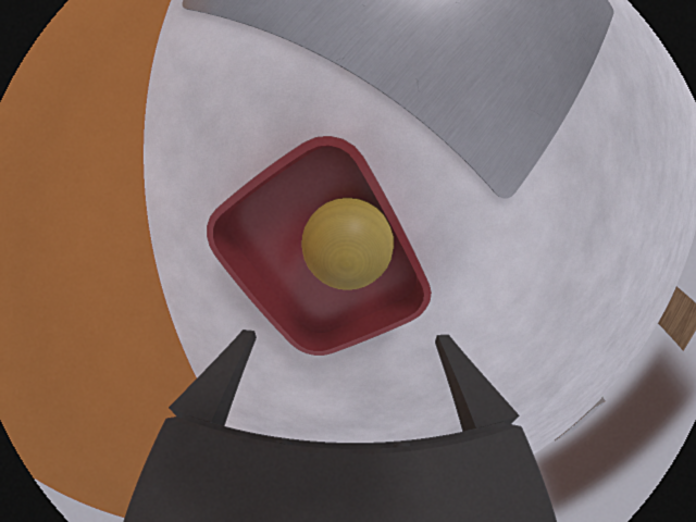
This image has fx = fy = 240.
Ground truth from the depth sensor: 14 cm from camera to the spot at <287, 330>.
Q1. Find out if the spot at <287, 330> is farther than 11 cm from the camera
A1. yes

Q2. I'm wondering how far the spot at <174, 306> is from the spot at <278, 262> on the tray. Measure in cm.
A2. 11

